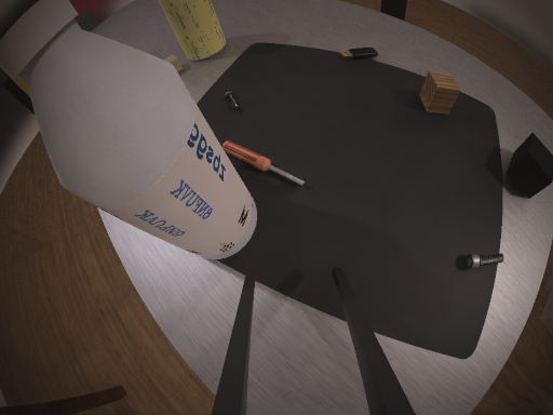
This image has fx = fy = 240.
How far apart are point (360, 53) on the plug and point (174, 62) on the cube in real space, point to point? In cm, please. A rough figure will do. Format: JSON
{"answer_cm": 25}
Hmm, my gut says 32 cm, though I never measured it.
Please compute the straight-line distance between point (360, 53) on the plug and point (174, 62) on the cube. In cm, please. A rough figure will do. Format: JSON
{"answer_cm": 25}
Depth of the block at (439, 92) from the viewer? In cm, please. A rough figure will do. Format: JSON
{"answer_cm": 17}
